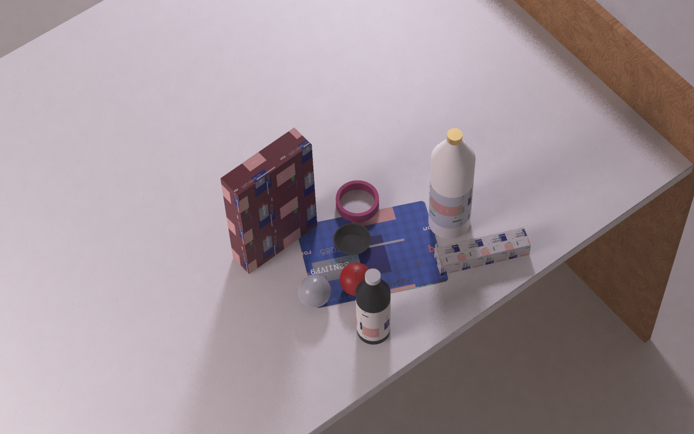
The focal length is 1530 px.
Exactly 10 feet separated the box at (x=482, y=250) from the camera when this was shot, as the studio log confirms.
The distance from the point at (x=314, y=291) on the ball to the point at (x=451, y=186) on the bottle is 1 foot.
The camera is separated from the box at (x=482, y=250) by 10 feet.
